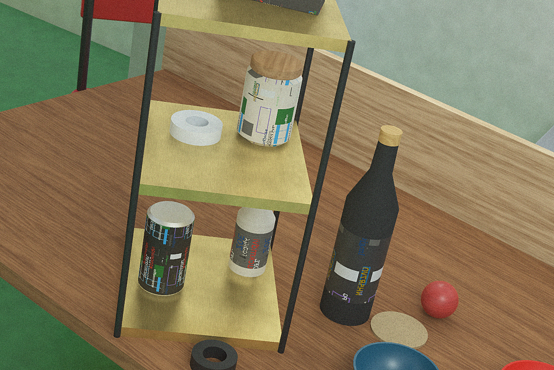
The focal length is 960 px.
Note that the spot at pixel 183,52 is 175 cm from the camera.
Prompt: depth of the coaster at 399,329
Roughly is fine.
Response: 119 cm.

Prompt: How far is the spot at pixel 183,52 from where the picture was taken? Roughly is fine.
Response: 175 cm.

